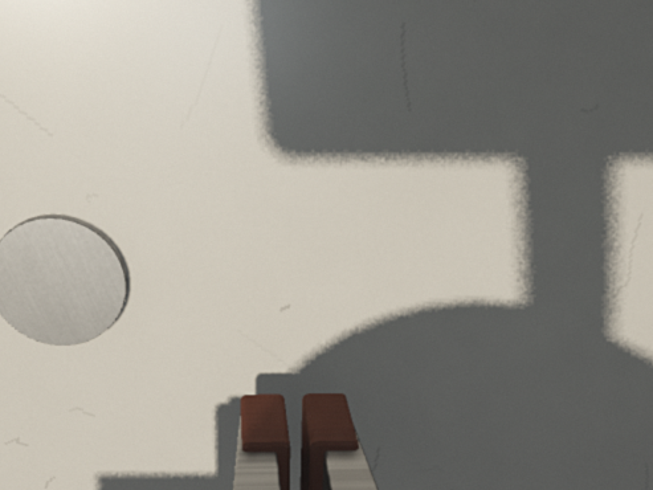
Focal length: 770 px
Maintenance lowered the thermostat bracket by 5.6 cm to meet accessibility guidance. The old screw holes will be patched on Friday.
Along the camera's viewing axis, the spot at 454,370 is 14.4 cm out.
